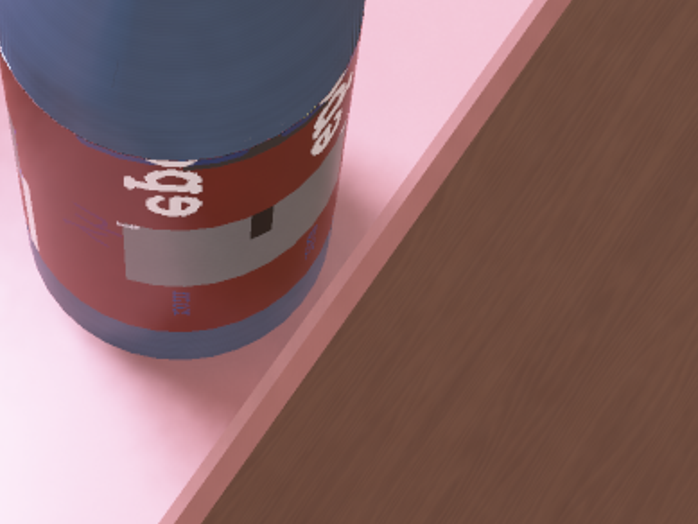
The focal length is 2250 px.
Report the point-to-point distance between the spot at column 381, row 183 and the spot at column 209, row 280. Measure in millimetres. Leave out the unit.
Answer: 62
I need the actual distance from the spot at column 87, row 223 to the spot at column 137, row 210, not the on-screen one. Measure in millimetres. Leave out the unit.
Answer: 16
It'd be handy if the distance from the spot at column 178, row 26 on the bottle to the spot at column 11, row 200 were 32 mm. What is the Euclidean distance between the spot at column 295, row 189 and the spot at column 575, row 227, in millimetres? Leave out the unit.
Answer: 963
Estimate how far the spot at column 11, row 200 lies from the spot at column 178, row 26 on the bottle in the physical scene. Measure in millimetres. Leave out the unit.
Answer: 124
